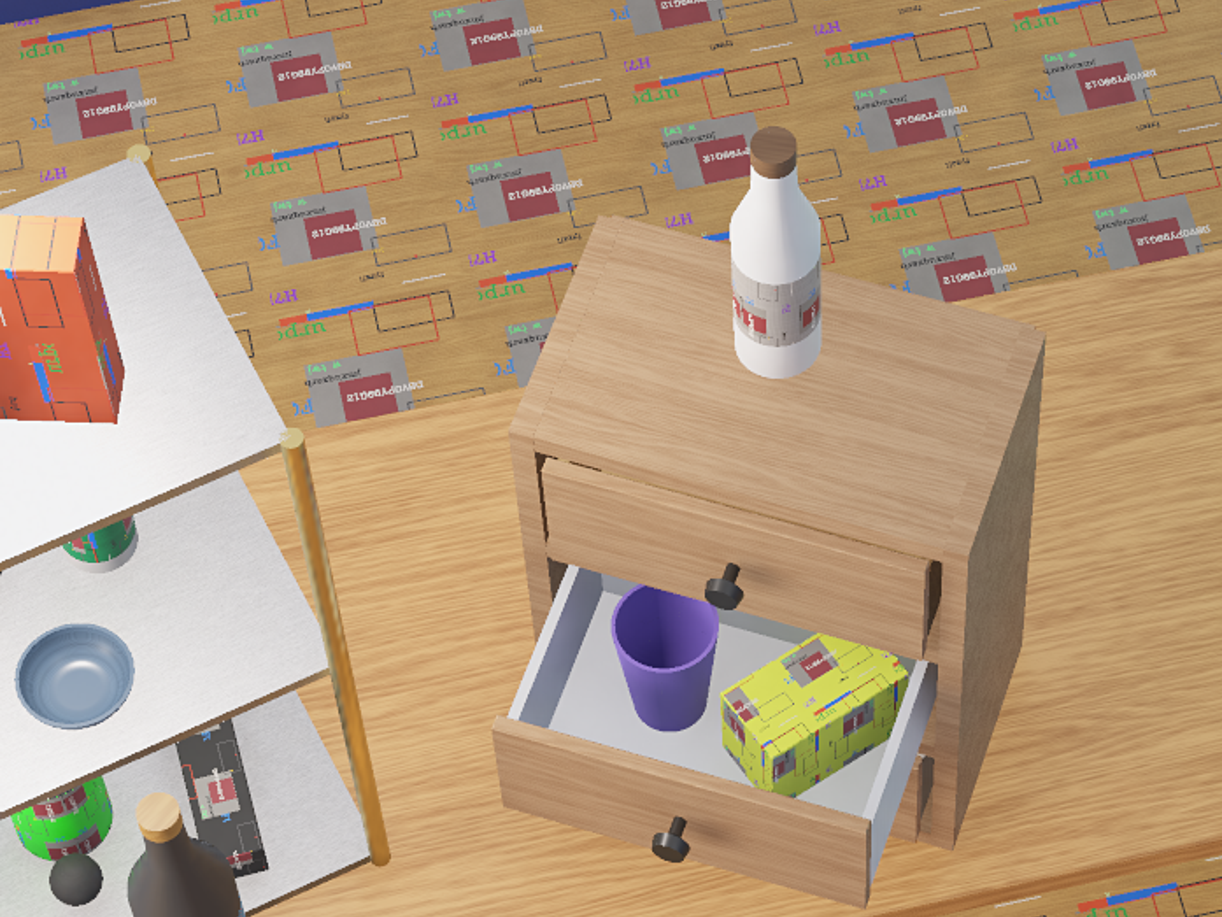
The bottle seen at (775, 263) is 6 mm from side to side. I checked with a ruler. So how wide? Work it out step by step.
6 mm can't be right, so I'll go by the picture.
Distance ≈ 277.7 cm
Edges: (731, 252), (819, 252)
Span in the image = 819 - 731 = 88 px
Focal length ≈ 4200 px
True span = distance * span in the image / focal length = 277.7 * 88 / 4200 = 5.8 cm
